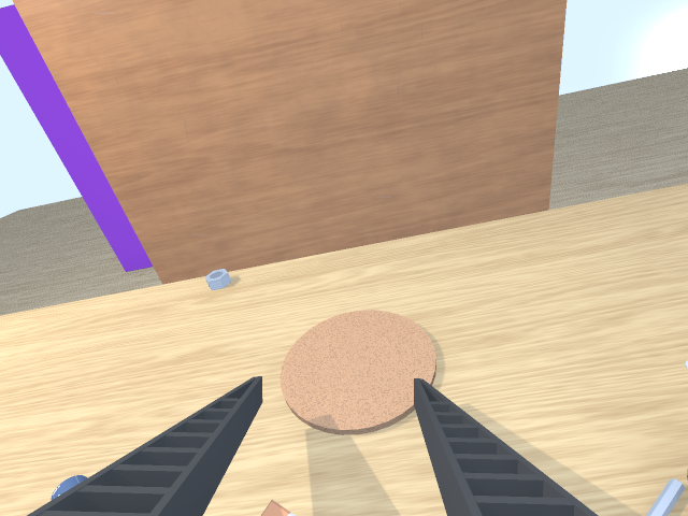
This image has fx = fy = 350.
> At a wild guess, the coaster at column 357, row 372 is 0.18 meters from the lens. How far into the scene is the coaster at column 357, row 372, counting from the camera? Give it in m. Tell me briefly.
The range from the camera to the coaster at column 357, row 372 is 0.196 meters.
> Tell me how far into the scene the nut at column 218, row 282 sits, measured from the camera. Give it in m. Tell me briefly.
The range from the camera to the nut at column 218, row 282 is 0.317 meters.
